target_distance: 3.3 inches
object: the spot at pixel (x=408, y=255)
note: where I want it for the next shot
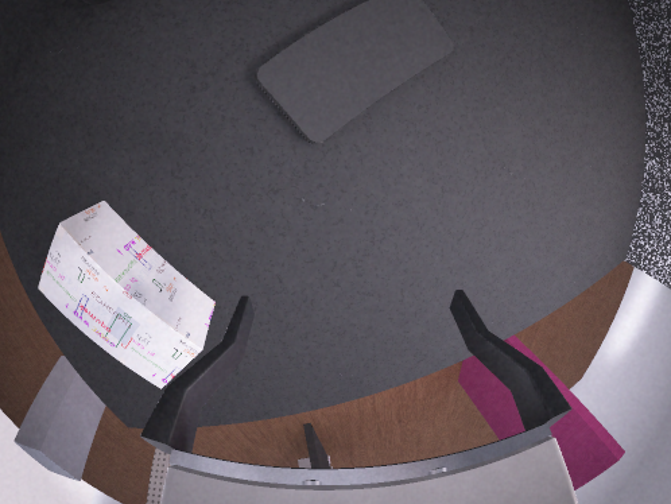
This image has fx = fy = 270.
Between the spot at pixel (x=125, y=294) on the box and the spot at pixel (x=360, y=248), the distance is 7.5 inches.
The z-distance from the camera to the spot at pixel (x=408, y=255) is 9.8 inches.
